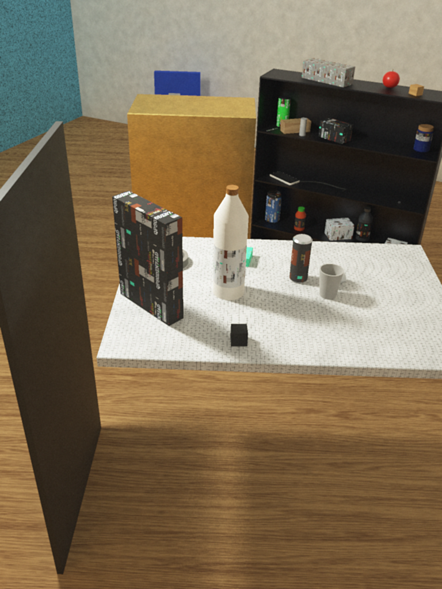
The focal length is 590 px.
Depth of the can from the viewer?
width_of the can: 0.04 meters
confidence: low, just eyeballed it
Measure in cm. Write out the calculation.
Actual span ≈ 5.1 cm
Endpoints: (291, 257), (309, 259)
Span in the image = √((309 − 291)² + (259 − 257)²) = 18 px
Distance from the camera = focal length × actual span ÷ span in the image = 590 × 5.1 ÷ 18 = 167.2 cm
